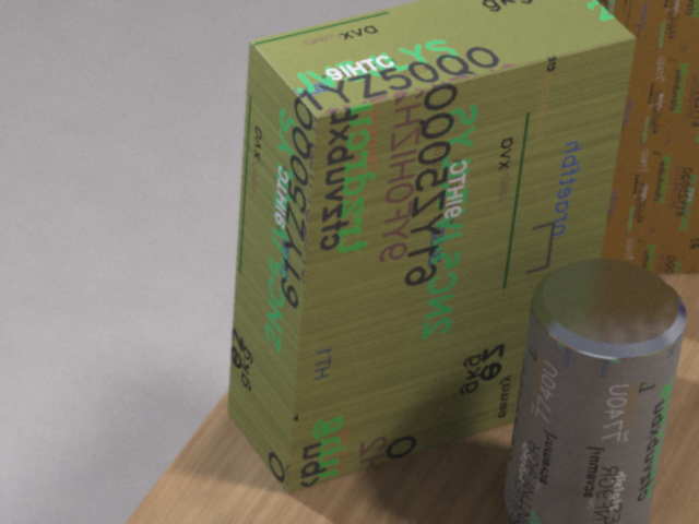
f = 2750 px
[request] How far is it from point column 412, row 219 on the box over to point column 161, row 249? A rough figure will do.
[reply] Close to 55 inches.
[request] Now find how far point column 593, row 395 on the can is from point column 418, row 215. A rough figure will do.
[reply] Looks like 4 inches.
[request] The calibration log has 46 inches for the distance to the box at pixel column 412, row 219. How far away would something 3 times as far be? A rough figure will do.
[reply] It works out to 138 inches.
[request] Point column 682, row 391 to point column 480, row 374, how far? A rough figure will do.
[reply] 5 inches
